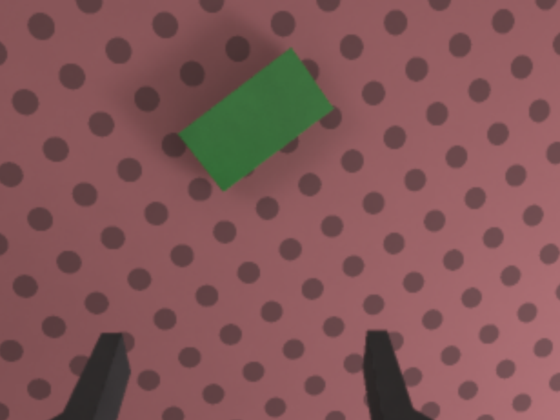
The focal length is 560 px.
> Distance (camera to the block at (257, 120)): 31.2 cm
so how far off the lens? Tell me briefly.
Using the given value, 31.2 cm.
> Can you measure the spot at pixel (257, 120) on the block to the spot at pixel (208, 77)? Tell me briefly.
I get 4.3 cm.
